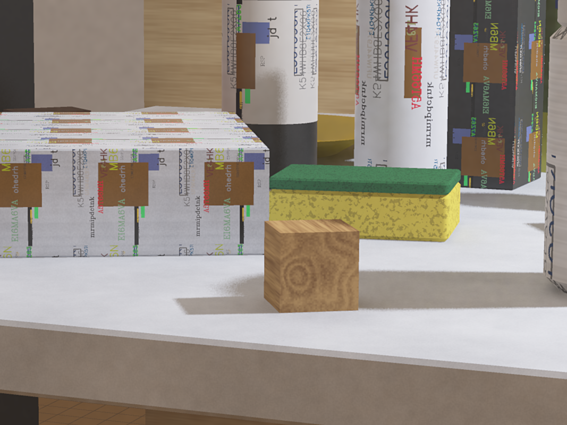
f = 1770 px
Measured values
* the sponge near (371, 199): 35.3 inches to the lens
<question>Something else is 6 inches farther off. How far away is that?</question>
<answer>41.3 inches</answer>
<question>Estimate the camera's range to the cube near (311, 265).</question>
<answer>28.2 inches</answer>
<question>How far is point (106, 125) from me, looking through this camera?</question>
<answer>37.3 inches</answer>
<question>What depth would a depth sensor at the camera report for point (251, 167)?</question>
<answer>33.3 inches</answer>
